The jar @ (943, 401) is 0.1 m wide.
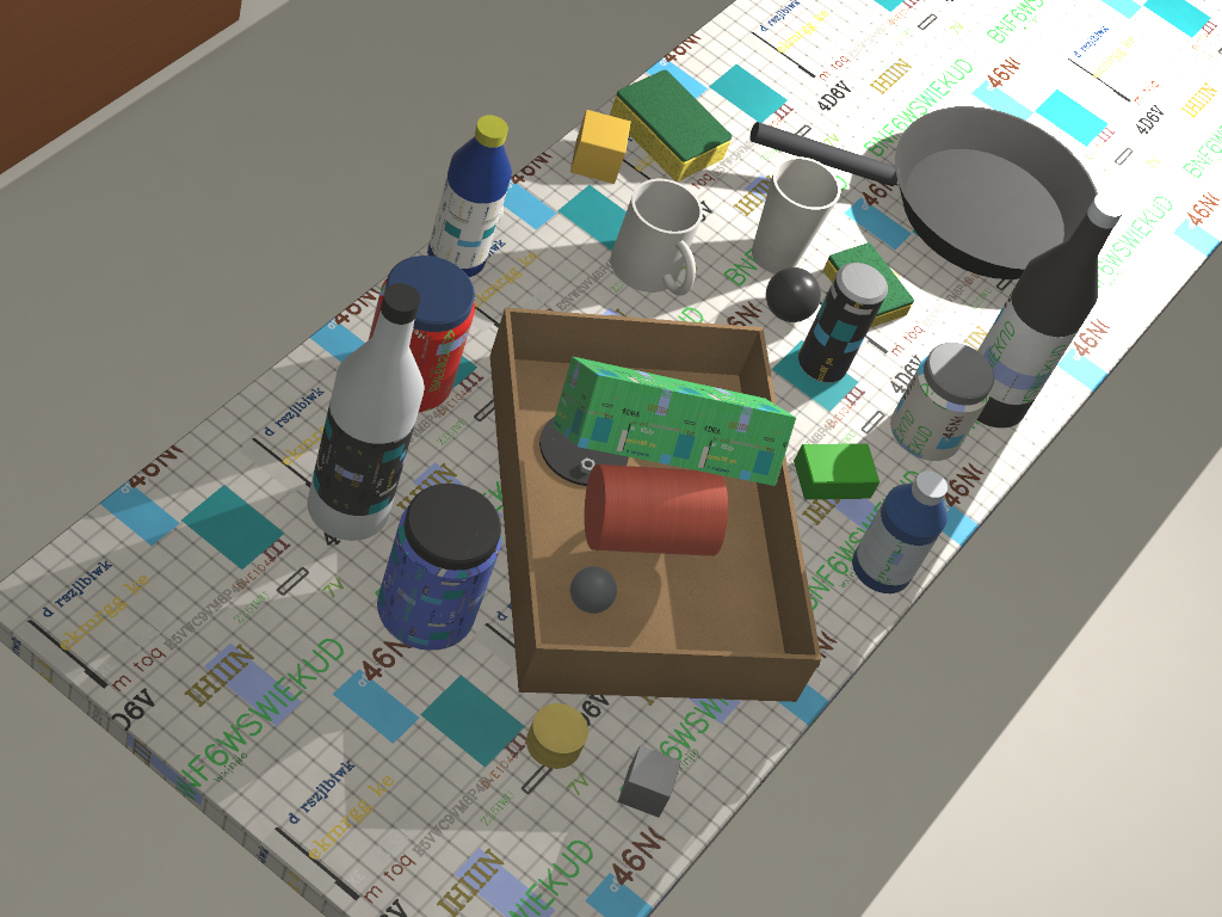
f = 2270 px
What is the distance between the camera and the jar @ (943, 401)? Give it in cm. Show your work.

True span = 10.0 cm, as given
Endpoints: (909, 383), (975, 419)
Span in pixels = sqrt((975 - 909)**2 + (419 - 383)**2) = 75 px
Depth = focal length * true span / span in pixels = 2270 * 10.0 / 75 = 302.7 cm
